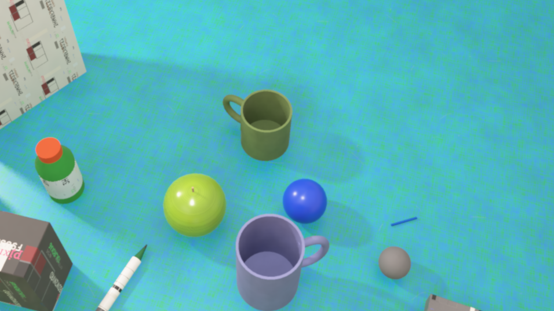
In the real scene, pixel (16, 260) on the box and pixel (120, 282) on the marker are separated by 14.7 cm, point to point.
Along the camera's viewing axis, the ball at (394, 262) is 79.6 cm out.
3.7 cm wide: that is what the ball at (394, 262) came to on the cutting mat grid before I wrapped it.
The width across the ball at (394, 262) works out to 3.7 cm.
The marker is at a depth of 77.2 cm.
